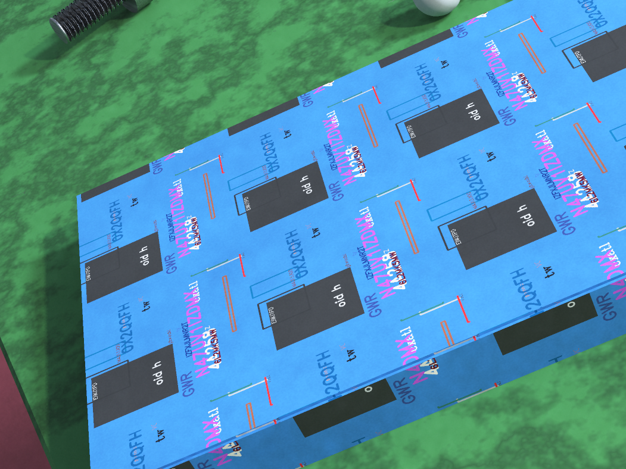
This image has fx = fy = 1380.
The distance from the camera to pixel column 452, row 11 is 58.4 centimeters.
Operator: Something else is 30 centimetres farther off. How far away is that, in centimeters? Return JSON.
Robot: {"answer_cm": 88.4}
